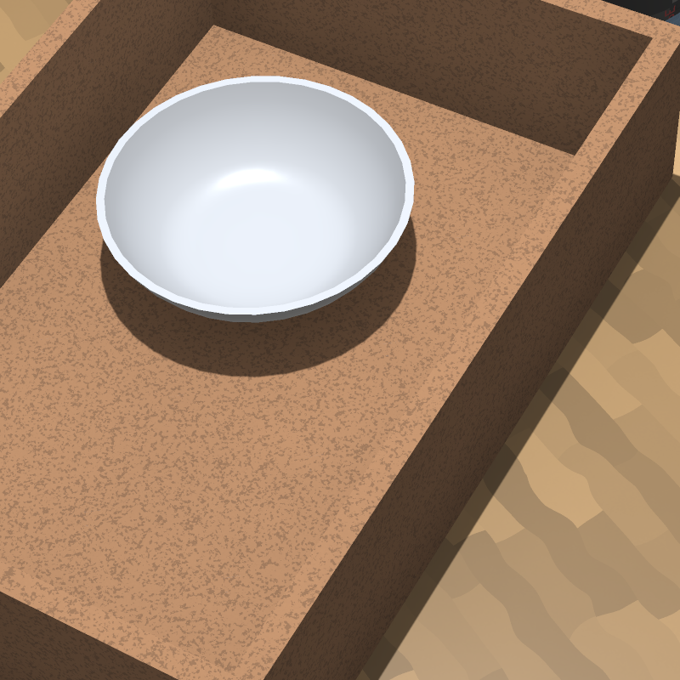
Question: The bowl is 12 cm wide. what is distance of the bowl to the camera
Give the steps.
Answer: True size ~ 12.0 cm (from the question)
Endpoints: (96, 199), (412, 199)
Size in pixels = 412 - 96 = 316 px
Focal length ~ 2340 px
Depth = focal length * true size / size in pixels = 2340 * 12.0 / 316 = 88.9 cm
